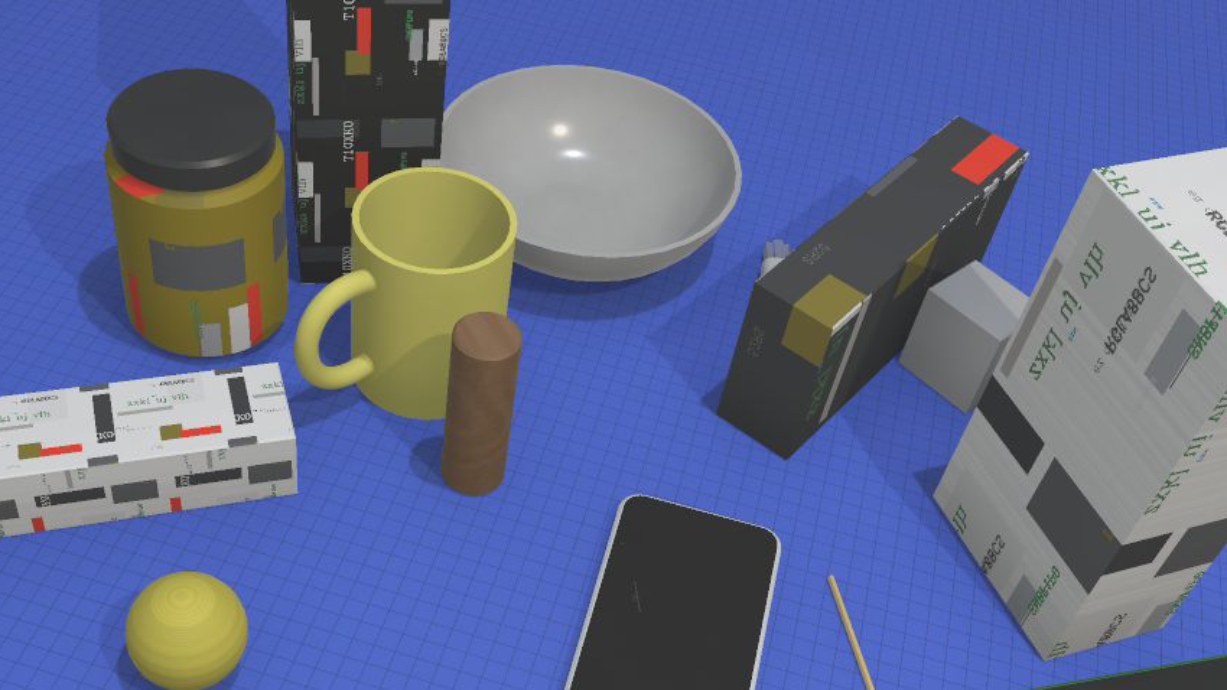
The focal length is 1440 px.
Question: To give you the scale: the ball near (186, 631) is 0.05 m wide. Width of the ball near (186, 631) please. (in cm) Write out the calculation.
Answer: True size ≈ 5.0 cm (from the question)
Answer: 5.0 cm
